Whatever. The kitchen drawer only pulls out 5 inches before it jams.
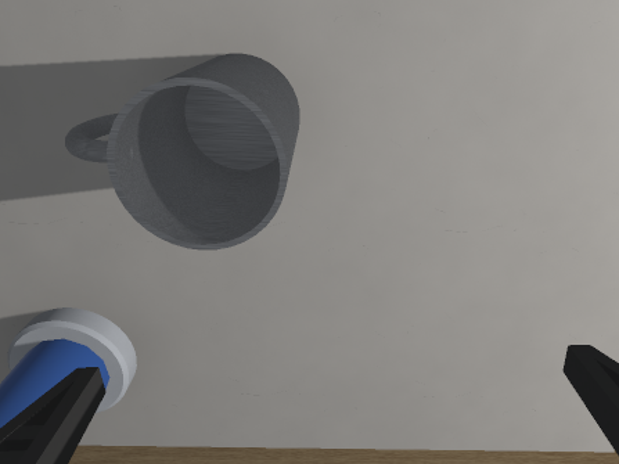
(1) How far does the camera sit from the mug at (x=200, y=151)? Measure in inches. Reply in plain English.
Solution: Relative to the camera, the mug at (x=200, y=151) sits at a depth of 12 inches.
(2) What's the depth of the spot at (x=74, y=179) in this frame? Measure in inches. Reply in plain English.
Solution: The z-distance from the camera to the spot at (x=74, y=179) is 13 inches.
